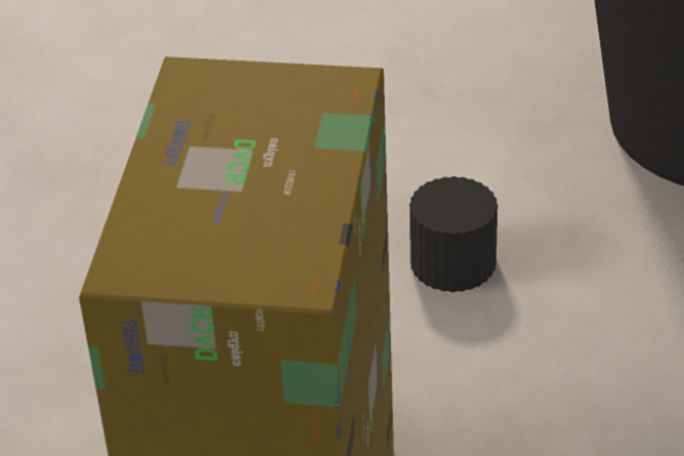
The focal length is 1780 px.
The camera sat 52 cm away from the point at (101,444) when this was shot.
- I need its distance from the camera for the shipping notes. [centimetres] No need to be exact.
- 52 cm
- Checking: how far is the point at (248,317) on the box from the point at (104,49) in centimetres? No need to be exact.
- 32 cm
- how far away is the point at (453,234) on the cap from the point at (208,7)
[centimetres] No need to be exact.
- 19 cm
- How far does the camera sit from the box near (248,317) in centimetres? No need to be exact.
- 37 cm
